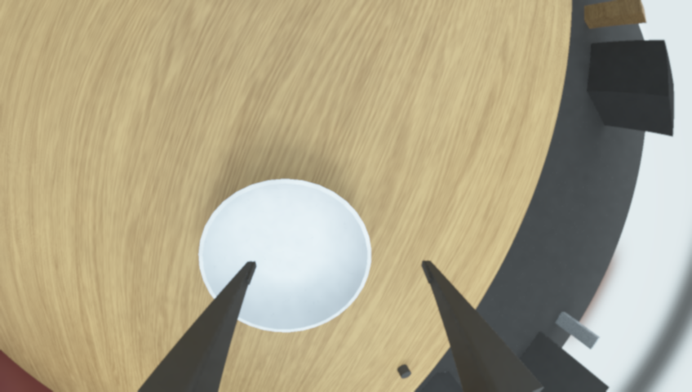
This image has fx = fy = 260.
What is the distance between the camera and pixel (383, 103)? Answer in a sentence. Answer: Pixel (383, 103) sits 215 mm from the camera.
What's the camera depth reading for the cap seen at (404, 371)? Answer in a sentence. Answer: The cap seen at (404, 371) is at a depth of 303 mm.
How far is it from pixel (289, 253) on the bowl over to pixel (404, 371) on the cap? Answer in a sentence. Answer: The distance from pixel (289, 253) on the bowl to pixel (404, 371) on the cap is 250 mm.
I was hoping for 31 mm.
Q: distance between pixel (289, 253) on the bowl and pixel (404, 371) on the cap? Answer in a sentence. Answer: As the crow flies, pixel (289, 253) on the bowl to pixel (404, 371) on the cap is 250 mm.
